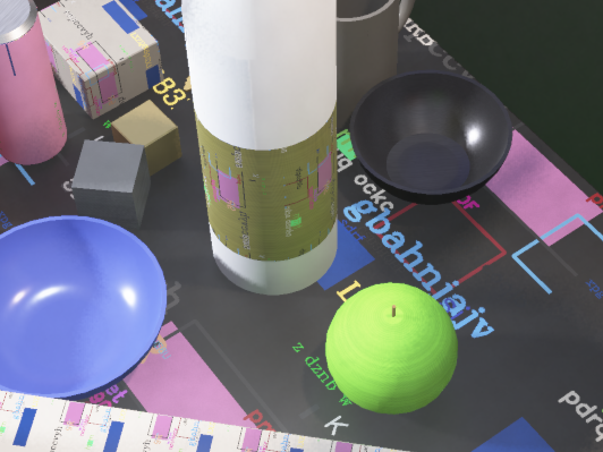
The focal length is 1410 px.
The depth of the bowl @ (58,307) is 96.2 cm.
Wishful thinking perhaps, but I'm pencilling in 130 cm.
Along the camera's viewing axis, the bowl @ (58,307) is 96.2 cm out.
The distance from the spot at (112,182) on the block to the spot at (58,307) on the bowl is 9.4 cm.
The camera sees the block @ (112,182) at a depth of 97.6 cm.
